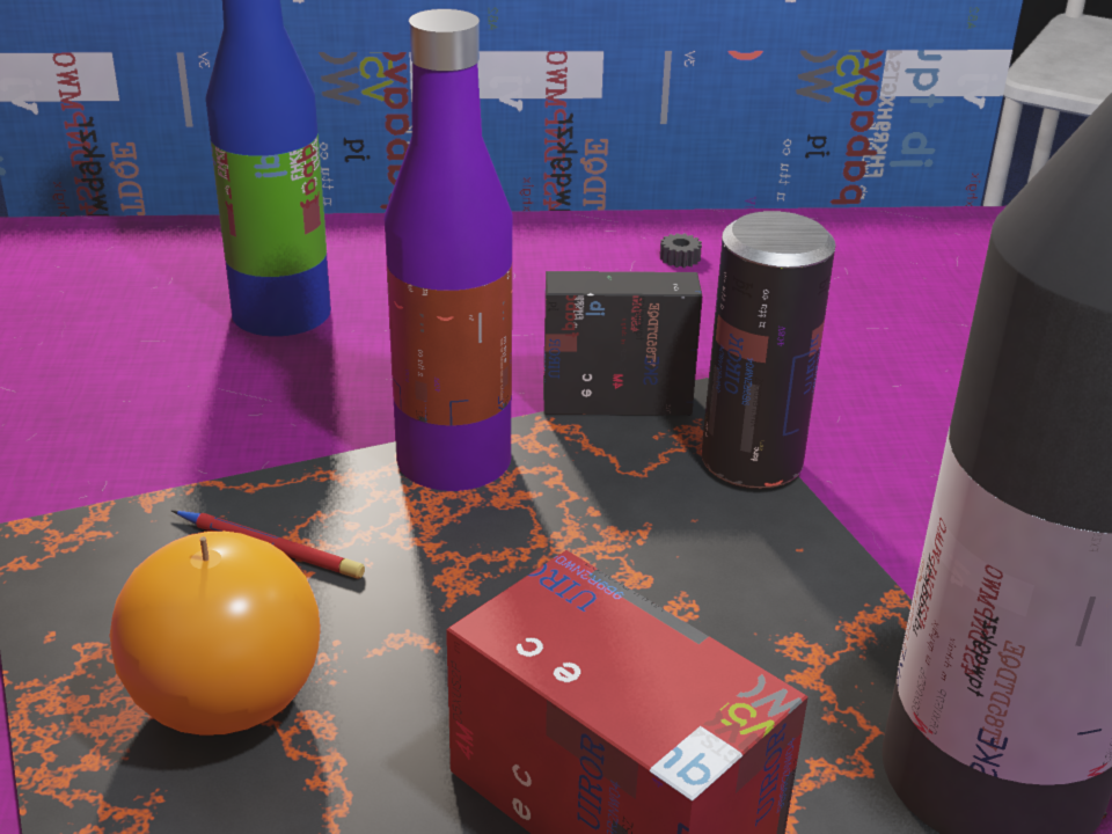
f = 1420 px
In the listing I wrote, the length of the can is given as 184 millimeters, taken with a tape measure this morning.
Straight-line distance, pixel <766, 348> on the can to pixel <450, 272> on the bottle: 203 millimeters.
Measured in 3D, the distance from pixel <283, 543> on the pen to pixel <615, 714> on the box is 315 millimeters.
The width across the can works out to 68 millimeters.
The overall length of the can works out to 184 millimeters.
